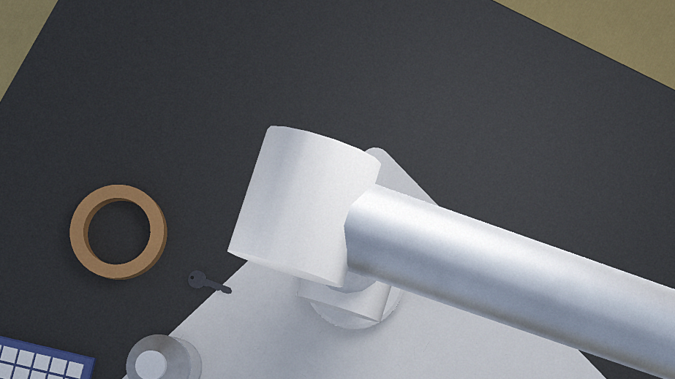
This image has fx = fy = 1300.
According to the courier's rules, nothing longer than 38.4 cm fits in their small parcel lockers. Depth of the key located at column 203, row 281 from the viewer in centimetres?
approx. 147.8 cm
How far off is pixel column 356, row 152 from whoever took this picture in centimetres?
approx. 90.9 cm
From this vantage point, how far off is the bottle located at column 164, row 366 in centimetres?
approx. 131.4 cm
